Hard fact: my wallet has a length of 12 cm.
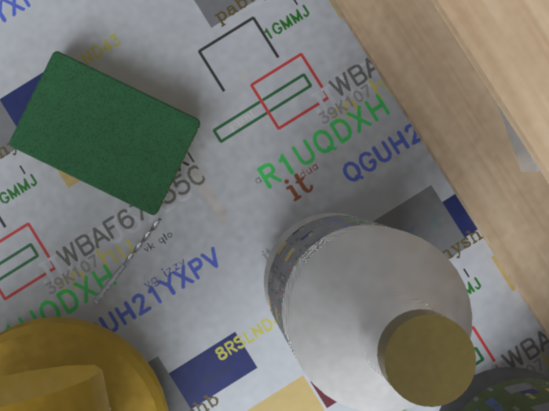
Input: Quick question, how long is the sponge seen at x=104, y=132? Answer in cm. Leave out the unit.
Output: 8.7
